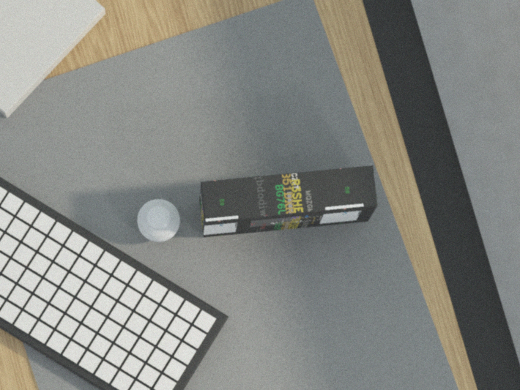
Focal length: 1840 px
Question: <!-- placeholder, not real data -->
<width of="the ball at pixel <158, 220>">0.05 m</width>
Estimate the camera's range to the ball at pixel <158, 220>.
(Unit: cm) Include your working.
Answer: Real size ≈ 4.2 cm
Edges: (138, 220), (179, 220)
Size in pixels = 179 − 138 = 41 px
Depth = focal length × real size / size in pixels = 1840 × 4.2 / 41 = 188.5 cm
